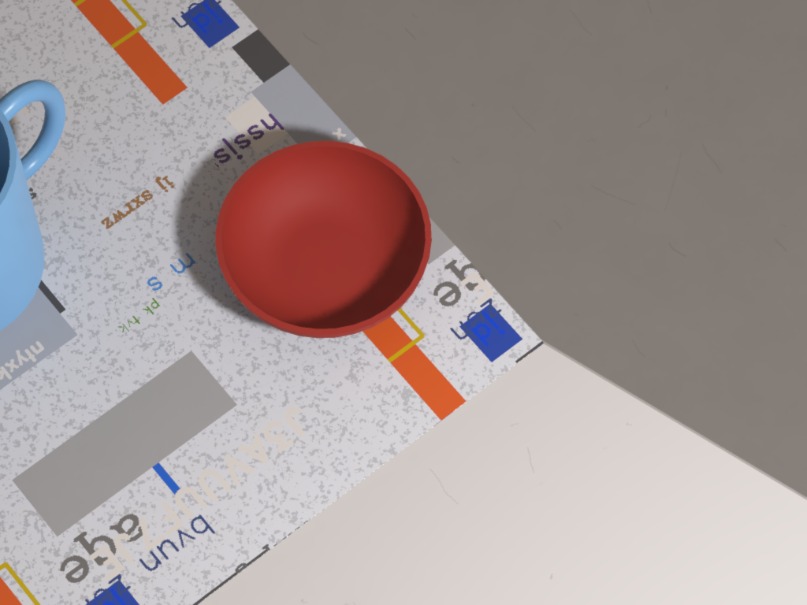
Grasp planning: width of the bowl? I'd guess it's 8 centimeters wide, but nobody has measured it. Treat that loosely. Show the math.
Depth ≈ 122.7 cm
Opposite edges: (216, 244), (431, 235)
Span in pixels = sqrt((431 - 216)^2 + (244 - 235)^2) = 215 px
Focal length ≈ 2600 px
Actual span = depth * span in pixels / focal length = 122.7 * 215 / 2600 = 10.1 cm
